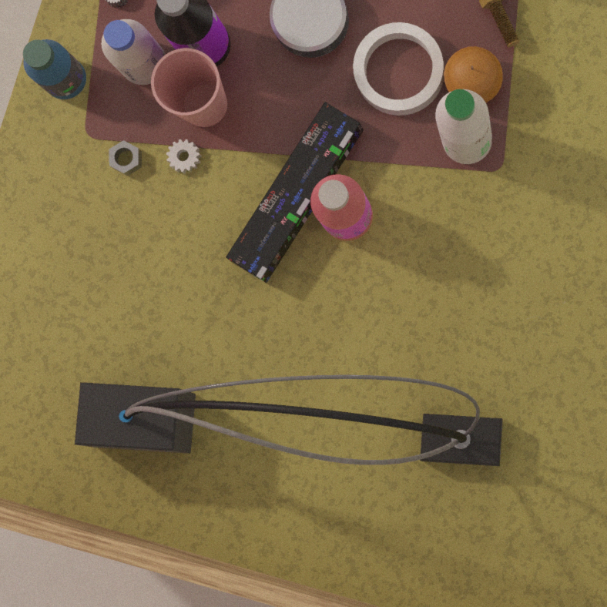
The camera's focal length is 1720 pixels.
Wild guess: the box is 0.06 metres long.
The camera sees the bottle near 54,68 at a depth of 1.84 metres.
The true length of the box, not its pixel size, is 0.2 metres.
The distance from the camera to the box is 1.88 metres.
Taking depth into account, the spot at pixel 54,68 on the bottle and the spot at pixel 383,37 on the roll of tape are 0.36 metres apart.
